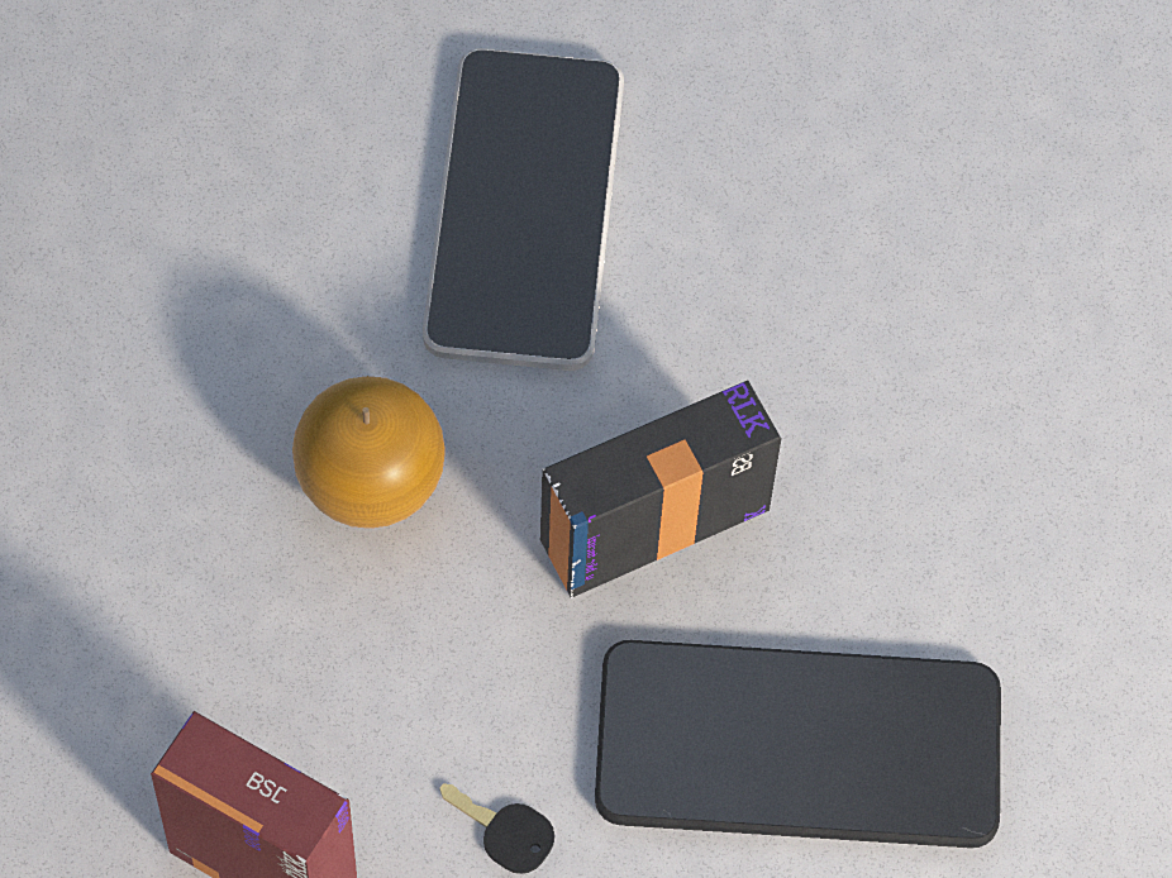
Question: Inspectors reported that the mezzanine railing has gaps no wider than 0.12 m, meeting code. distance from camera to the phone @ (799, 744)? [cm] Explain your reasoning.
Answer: Actual size ≈ 7.4 cm
Endpoints: (795, 835), (806, 652)
Apparent size = sqrt((806 - 795)^2 + (835 - 652)^2) = 183 px
Focal length ≈ 3630 px
Distance from the camera = focal length * actual size / apparent size = 3630 * 7.4 / 183 = 146.8 cm
